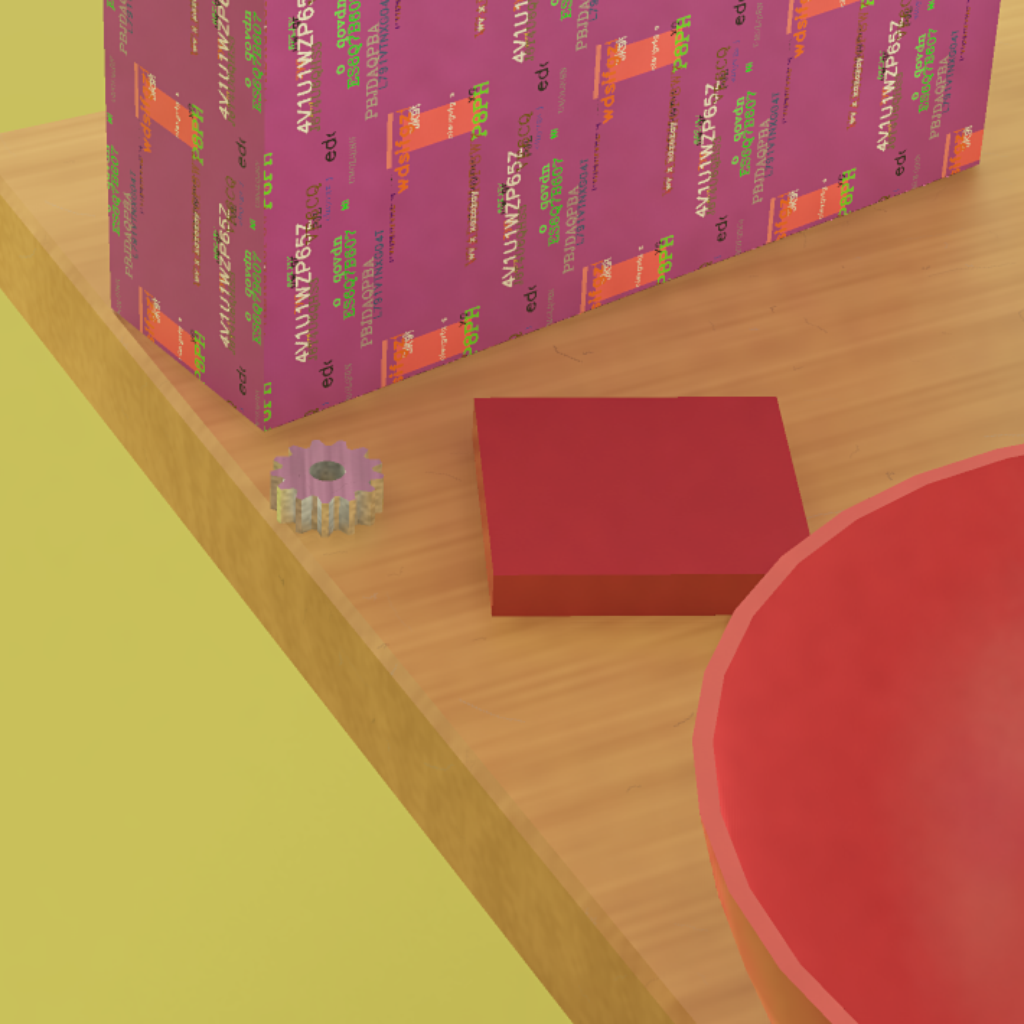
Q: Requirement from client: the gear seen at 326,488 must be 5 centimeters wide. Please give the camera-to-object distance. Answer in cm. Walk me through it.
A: Physical size ~ 2.2 cm
Endpoints: (270, 488), (382, 488)
Size in pixels = 382 - 270 = 112 px
Focal length ~ 3520 px
Distance from the camera = focal length * physical size / size in pixels = 3520 * 2.2 / 112 = 69.1 cm
